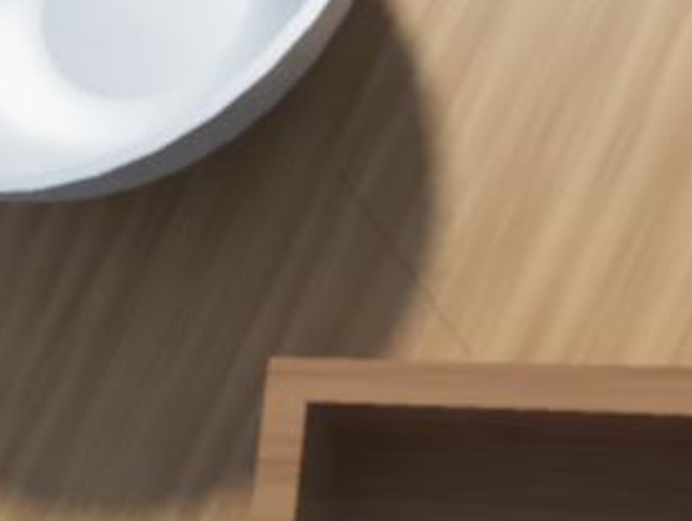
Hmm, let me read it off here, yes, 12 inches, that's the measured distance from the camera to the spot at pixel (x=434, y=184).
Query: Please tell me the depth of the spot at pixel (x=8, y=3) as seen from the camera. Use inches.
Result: around 14 inches
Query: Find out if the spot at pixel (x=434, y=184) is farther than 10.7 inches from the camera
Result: yes
